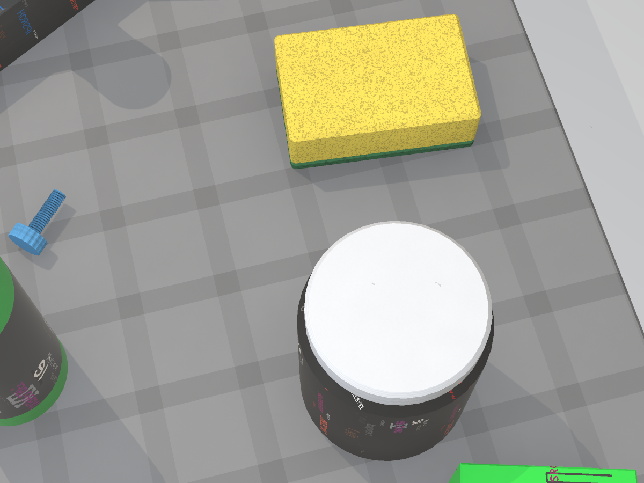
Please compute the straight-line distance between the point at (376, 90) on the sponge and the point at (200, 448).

0.208 meters.

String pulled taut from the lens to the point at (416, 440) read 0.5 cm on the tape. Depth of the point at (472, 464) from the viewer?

0.478 meters.

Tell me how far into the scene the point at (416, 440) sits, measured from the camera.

0.5 cm can't be right. It looks like about 0.5 meters.

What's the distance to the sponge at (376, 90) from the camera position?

0.583 meters.

